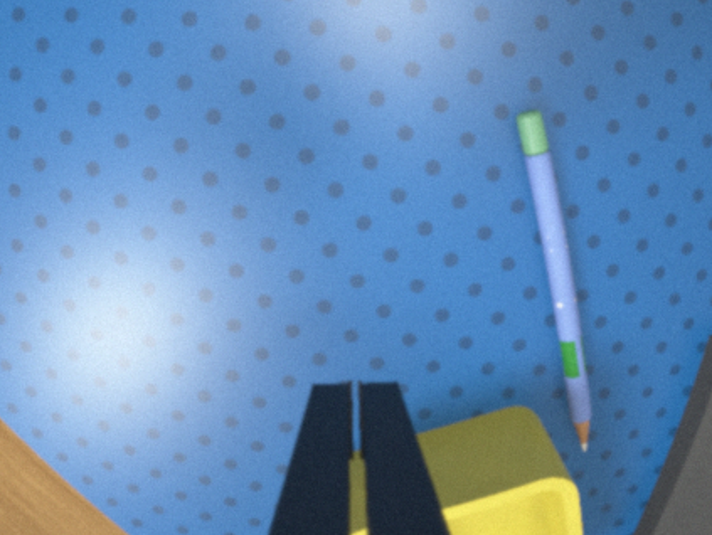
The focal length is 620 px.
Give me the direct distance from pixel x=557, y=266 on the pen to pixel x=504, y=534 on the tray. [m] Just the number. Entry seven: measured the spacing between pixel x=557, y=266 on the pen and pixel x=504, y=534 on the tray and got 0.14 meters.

0.14

